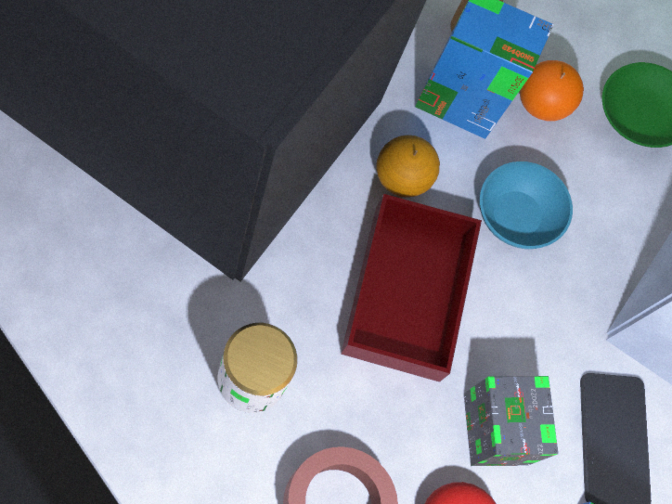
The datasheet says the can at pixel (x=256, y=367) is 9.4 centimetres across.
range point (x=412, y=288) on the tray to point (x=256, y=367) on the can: 32.1 centimetres.
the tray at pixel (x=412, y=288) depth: 160.9 centimetres.
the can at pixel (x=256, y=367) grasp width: 9.4 centimetres.
